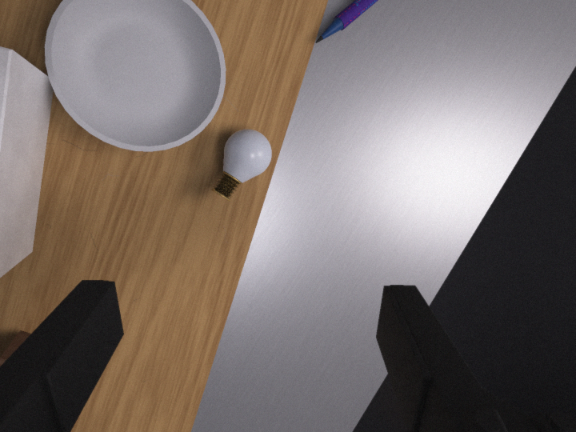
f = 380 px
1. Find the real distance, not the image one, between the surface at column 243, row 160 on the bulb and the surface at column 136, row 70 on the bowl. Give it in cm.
about 8 centimeters
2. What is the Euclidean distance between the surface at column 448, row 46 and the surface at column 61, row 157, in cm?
about 28.1 centimeters
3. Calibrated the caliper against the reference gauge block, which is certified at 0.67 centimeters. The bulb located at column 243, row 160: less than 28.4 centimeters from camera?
yes
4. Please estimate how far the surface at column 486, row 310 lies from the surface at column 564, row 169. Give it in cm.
about 61 centimeters
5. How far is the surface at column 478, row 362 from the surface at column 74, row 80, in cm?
about 162.2 centimeters
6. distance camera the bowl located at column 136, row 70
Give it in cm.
about 22.2 centimeters
